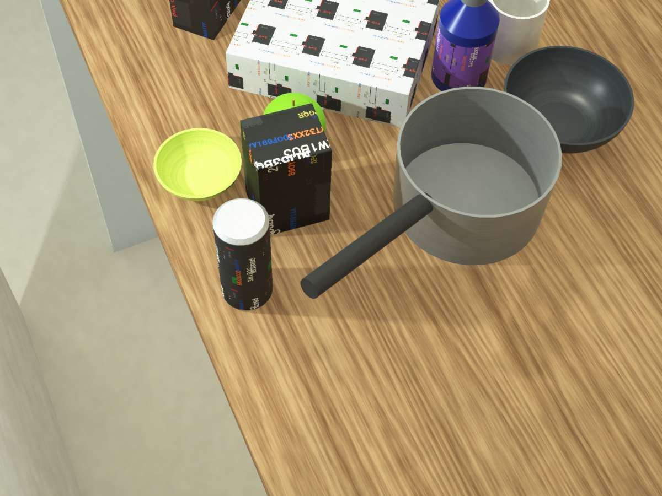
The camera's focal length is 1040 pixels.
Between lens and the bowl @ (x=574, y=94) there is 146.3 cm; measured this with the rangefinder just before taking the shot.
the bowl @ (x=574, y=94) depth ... 146.3 cm
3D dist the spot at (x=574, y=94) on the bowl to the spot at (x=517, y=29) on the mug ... 12.3 cm
